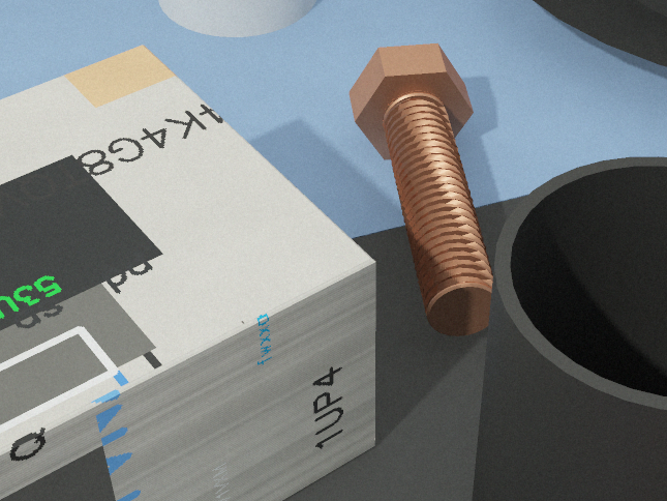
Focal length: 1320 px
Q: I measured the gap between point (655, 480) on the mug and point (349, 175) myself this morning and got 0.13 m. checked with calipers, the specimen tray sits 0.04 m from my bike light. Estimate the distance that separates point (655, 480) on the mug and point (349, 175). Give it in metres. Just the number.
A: 0.13
